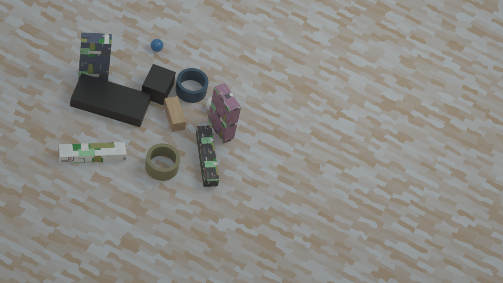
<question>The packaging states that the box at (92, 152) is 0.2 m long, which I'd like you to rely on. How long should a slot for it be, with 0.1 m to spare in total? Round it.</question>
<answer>0.3 m</answer>
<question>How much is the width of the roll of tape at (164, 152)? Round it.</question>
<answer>0.1 m</answer>
